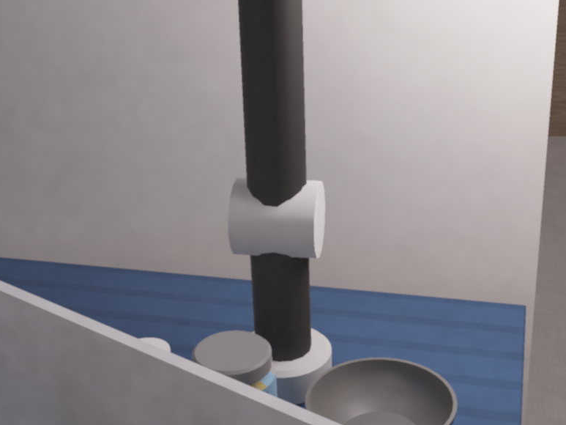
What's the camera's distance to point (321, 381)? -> About 74.4 centimeters.
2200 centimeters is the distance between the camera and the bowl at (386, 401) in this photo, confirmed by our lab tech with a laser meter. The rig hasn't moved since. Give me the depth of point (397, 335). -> About 86.7 centimeters.
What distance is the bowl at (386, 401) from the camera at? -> It looks closer to 75.8 centimeters, so I'd double-check that 2200 centimeters.
